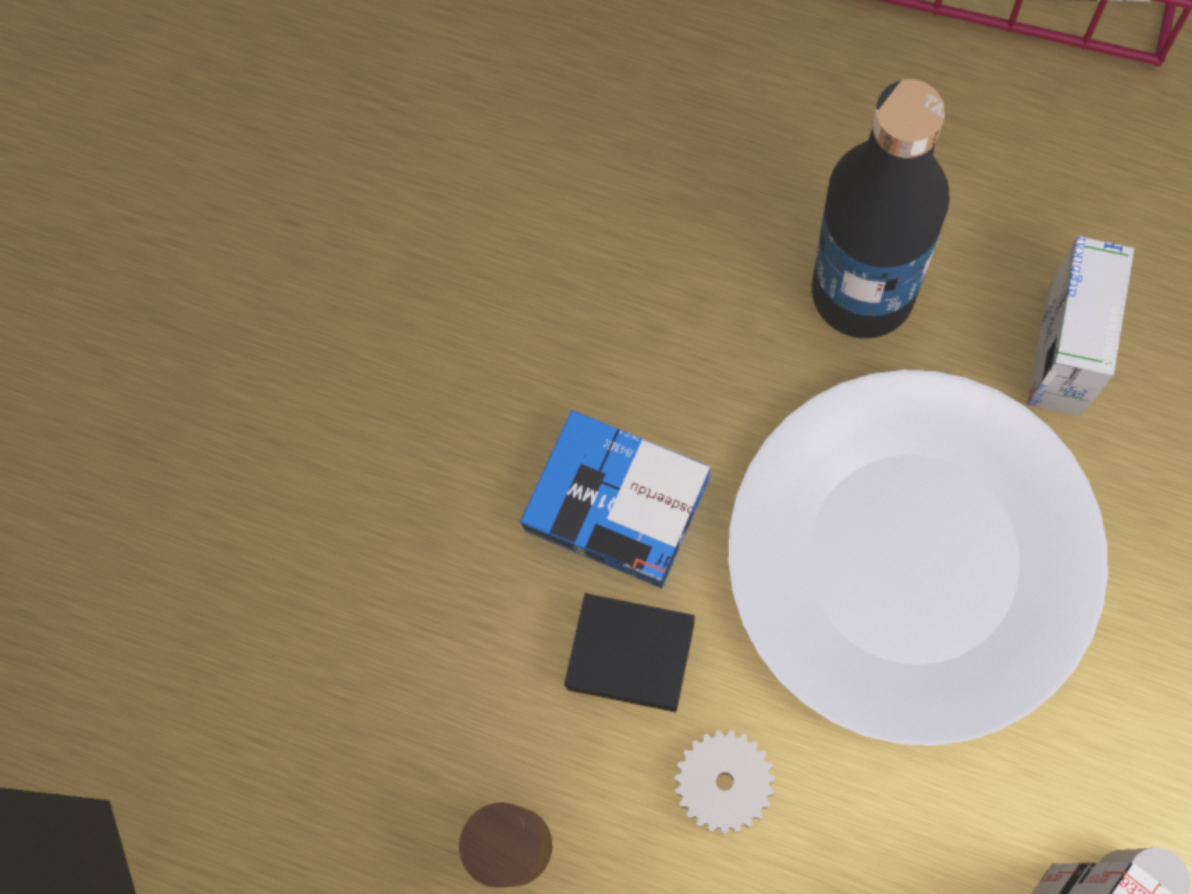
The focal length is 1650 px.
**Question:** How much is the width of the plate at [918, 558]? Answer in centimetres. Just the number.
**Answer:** 20

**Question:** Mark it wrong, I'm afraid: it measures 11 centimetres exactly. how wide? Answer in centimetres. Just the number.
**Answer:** 11

